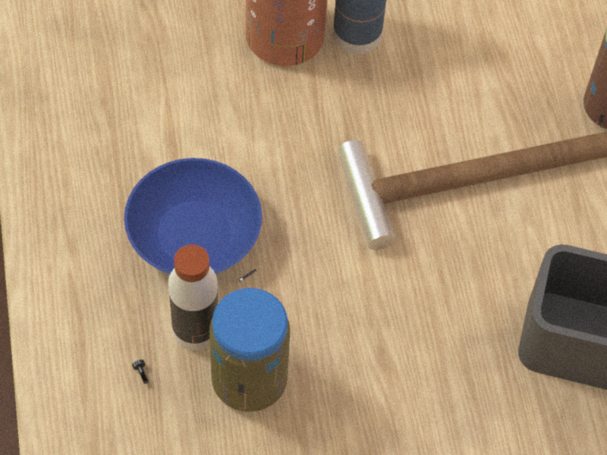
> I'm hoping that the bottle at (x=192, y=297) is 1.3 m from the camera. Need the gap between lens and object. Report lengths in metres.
Approximately 1.38 m.
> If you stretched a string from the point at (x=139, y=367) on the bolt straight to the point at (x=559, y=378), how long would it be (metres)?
Approximately 0.38 m.
